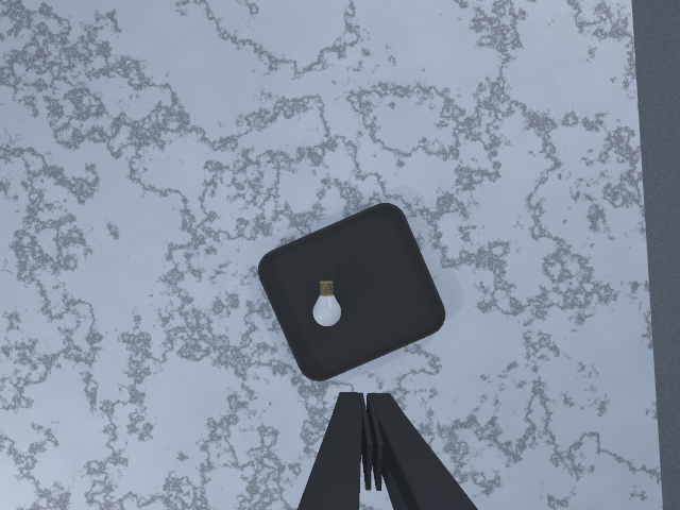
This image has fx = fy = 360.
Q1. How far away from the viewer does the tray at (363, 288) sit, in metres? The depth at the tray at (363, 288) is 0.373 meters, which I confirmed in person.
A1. 0.373 meters.

